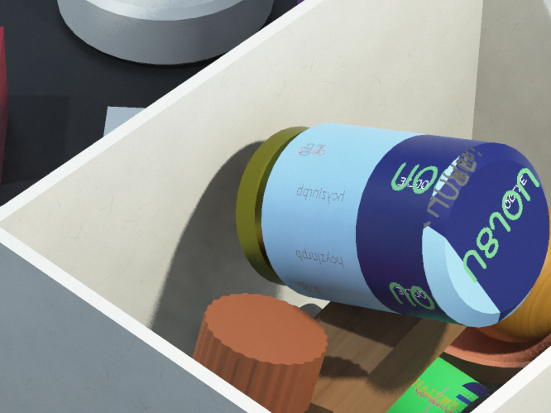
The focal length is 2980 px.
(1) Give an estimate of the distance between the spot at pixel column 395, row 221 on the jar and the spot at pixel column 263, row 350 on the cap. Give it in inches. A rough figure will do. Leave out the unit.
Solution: 3
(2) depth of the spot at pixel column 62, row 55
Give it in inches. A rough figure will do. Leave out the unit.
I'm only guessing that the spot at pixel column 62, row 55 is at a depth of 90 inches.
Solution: 57
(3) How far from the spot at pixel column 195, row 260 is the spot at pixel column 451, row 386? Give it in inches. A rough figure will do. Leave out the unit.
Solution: 5
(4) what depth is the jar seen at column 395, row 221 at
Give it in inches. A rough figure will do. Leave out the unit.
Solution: 44
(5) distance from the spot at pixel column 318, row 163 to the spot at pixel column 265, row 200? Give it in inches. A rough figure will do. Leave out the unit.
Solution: 1
